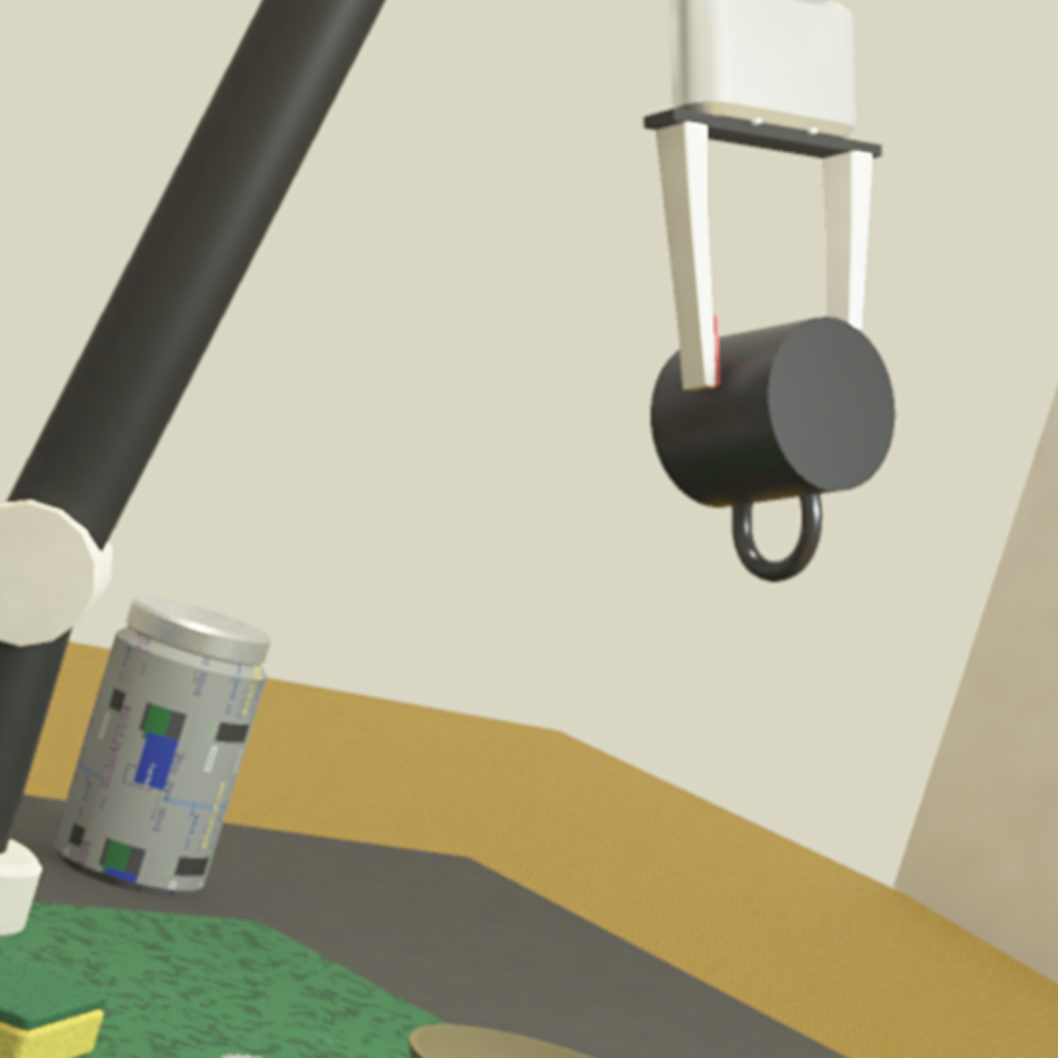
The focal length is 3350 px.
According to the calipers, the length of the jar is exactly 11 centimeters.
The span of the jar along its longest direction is 11 centimeters.
